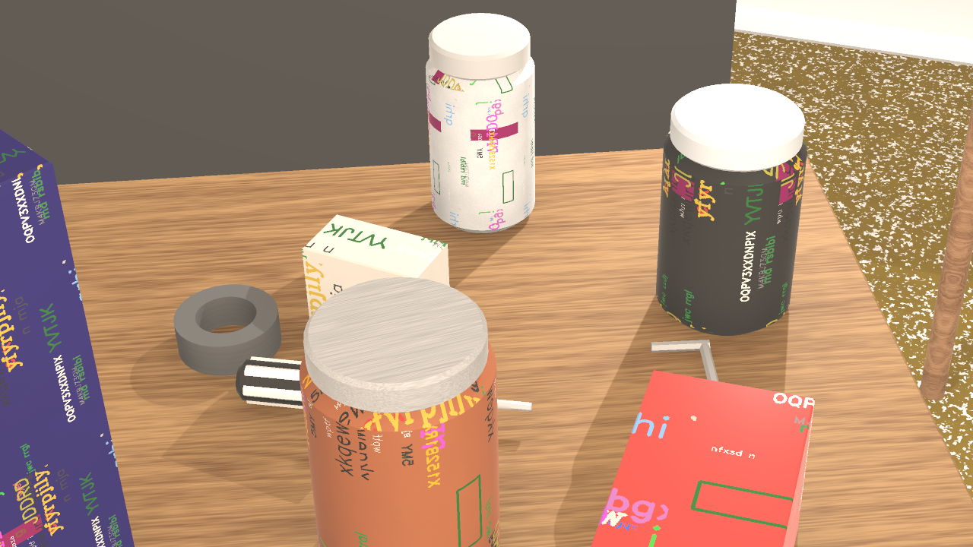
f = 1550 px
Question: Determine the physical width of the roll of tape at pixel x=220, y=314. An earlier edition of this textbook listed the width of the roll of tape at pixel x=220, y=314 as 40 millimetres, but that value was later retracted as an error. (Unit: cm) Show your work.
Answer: Distance from the camera: about 80.3 cm
Endpoints: (176, 338), (279, 321)
Span in the image = sqrt((279 - 176)^2 + (338 - 321)^2) = 104 px
Physical span = distance from the camera * span in the image / focal length = 80.3 * 104 / 1550 = 5.4 cm
